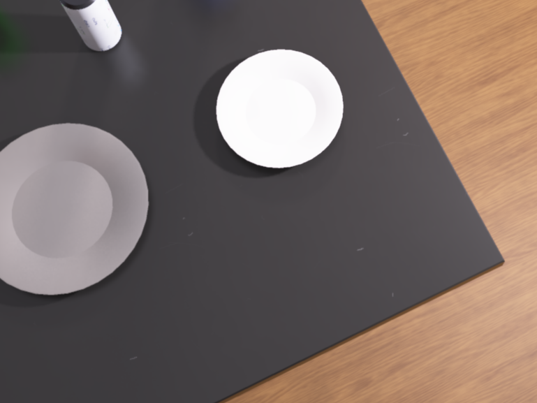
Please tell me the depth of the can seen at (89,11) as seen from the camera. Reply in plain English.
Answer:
Somewhere near 4.2 ft.
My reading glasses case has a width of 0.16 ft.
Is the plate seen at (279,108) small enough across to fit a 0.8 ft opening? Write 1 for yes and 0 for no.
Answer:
1
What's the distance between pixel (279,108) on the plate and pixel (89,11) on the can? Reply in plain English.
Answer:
It comes to 0.9 ft.
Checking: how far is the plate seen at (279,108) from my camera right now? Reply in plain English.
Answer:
Roughly 4.4 ft from the viewpoint.
